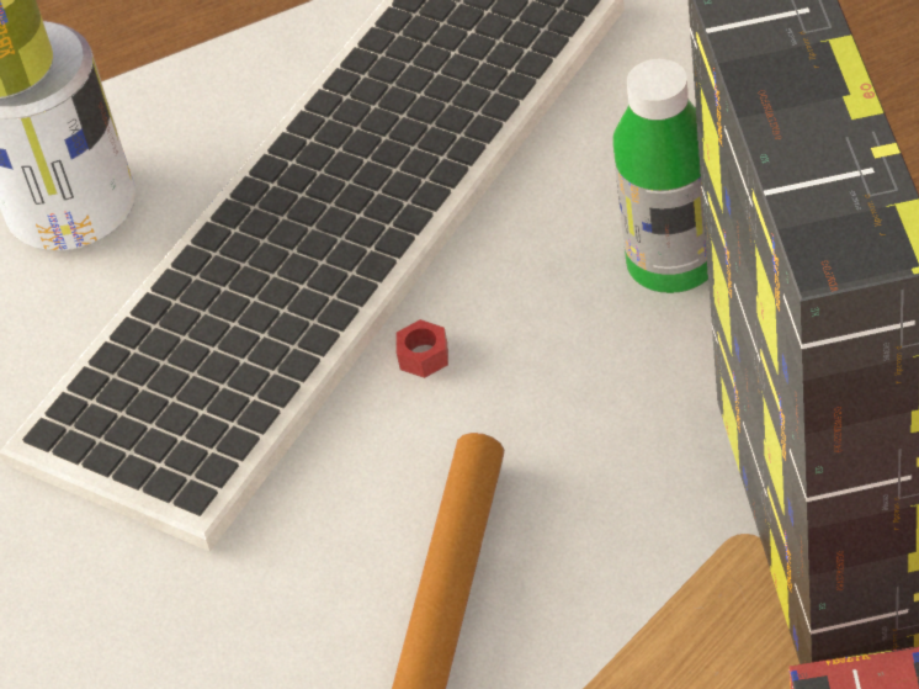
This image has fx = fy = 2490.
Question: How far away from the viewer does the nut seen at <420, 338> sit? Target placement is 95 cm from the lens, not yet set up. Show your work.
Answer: True span ≈ 2.6 cm
Endpoints: (396, 350), (447, 347)
Span in pixels = √((447 - 396)² + (350 - 347)²) = 51 px
Depth = focal length × true span / span in pixels = 2490 × 2.6 / 51 = 126.9 cm
